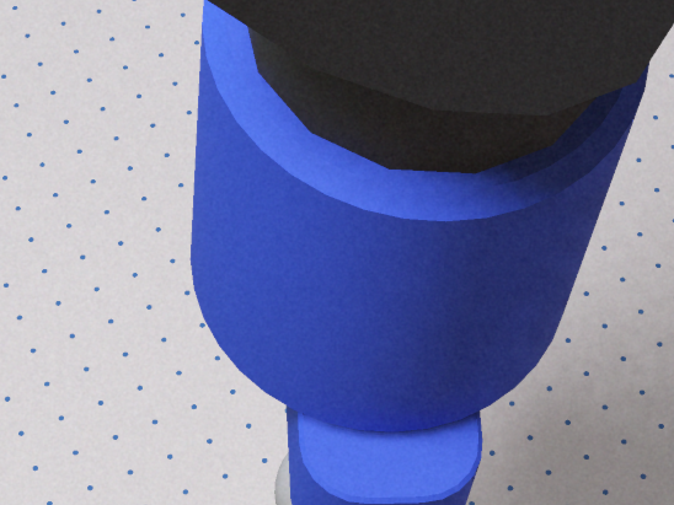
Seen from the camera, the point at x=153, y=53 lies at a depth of 67 cm.
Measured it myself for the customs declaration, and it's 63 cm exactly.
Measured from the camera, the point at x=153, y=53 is 63 cm away.
